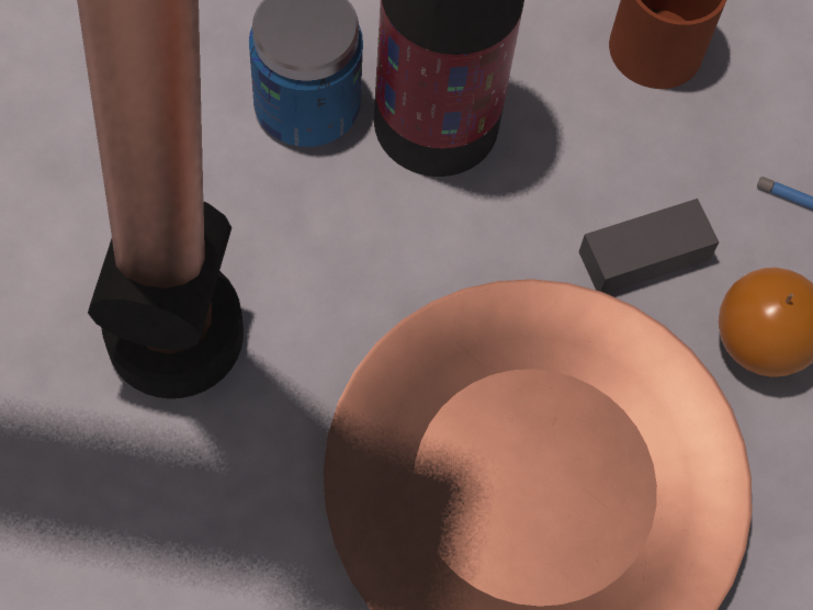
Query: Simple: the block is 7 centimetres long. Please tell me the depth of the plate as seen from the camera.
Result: 79 centimetres
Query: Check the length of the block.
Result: 7 centimetres
